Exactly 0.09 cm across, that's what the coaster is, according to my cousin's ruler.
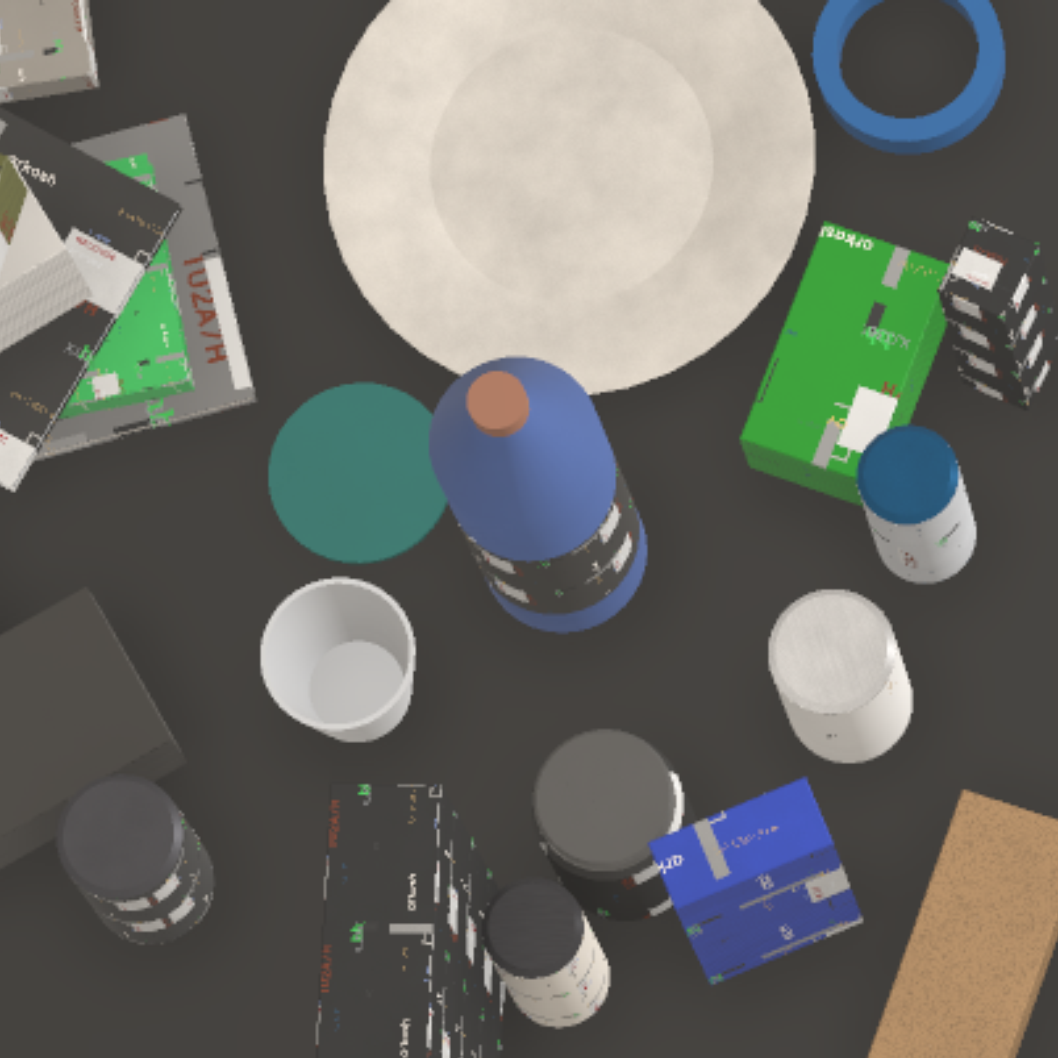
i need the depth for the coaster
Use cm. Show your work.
0.09 cm can't be right, so I'll go by the picture.
Actual size ≈ 8.7 cm
Edges: (269, 490), (430, 460)
Size in pixels = √((430 - 269)² + (490 - 460)²) = 164 px
Focal length ≈ 10240 px
Depth = focal length × actual size / size in pixels = 10240 × 8.7 / 164 = 543.2 cm
